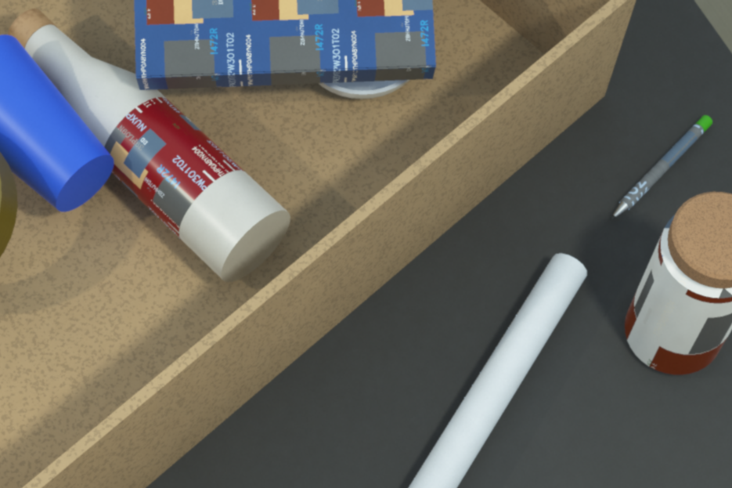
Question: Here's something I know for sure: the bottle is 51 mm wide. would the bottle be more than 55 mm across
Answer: no

